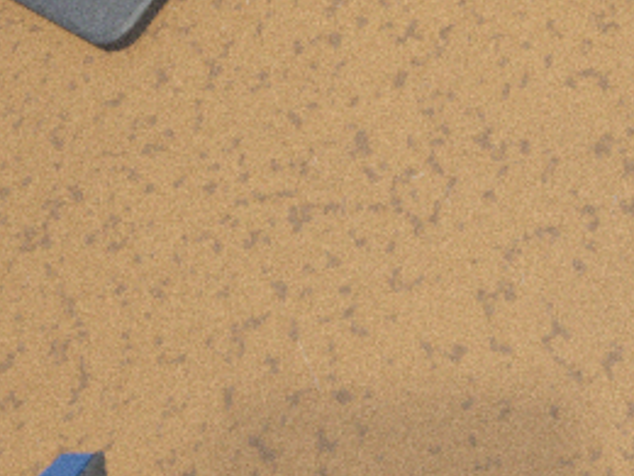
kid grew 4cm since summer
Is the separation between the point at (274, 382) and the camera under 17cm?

No

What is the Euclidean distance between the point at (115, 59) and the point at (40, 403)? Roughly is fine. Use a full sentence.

The direct distance between the point at (115, 59) and the point at (40, 403) works out to 10cm.

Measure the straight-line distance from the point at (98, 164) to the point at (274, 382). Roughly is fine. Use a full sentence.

In the real scene, the point at (98, 164) and the point at (274, 382) are separated by 9cm, point to point.

